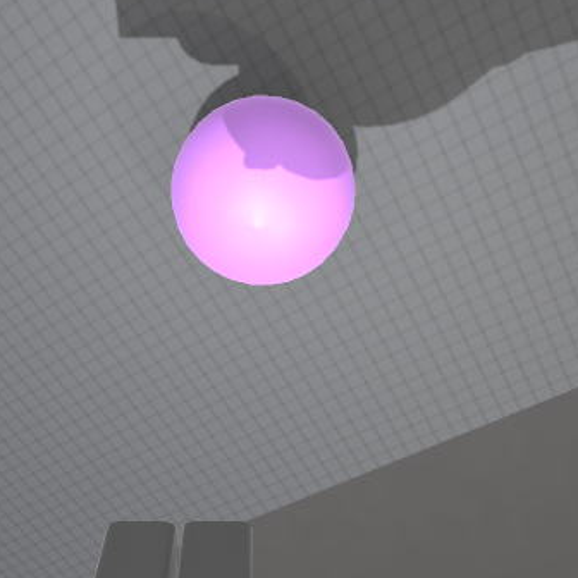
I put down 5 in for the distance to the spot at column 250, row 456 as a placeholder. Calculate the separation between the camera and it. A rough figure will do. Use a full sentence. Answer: Measured from the camera, the spot at column 250, row 456 is 14 in away.
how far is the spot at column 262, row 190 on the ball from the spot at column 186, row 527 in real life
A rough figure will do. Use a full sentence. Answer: The vector from the spot at column 262, row 190 on the ball to the spot at column 186, row 527 has a length of 6 in.
